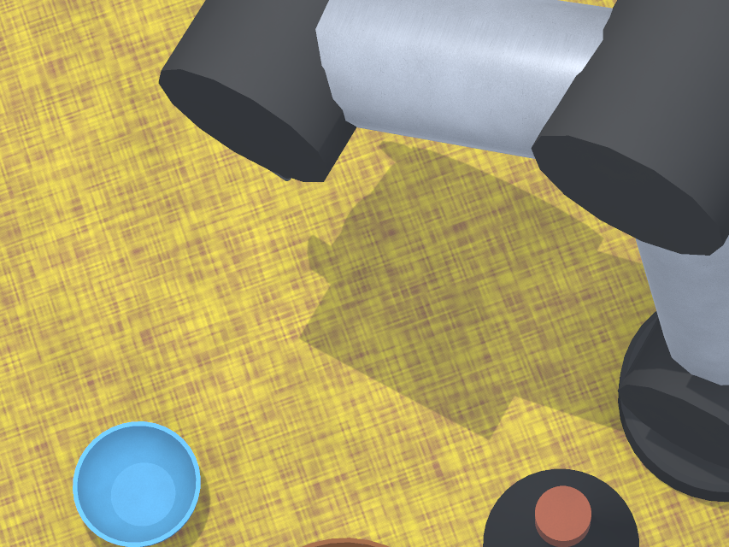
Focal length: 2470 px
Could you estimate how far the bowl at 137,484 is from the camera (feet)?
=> 5.4 feet
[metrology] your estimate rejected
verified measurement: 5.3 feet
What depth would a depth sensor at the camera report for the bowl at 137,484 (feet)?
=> 5.3 feet
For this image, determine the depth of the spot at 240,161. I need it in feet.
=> 5.5 feet
